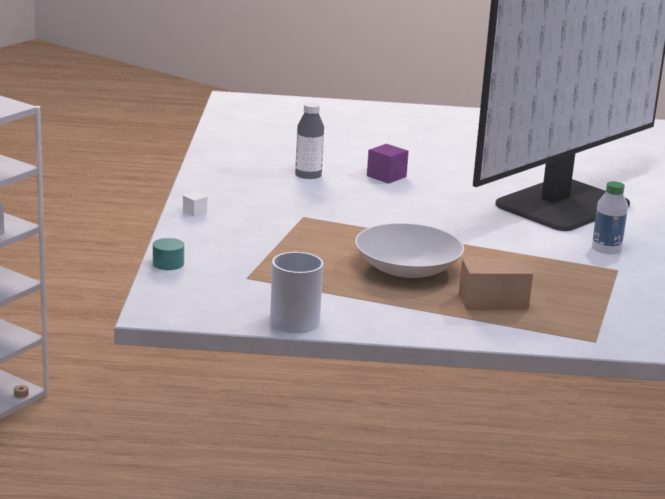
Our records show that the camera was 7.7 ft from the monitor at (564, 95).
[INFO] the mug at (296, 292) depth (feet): 6.3
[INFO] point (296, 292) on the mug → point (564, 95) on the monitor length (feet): 2.3
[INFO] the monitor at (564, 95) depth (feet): 7.7
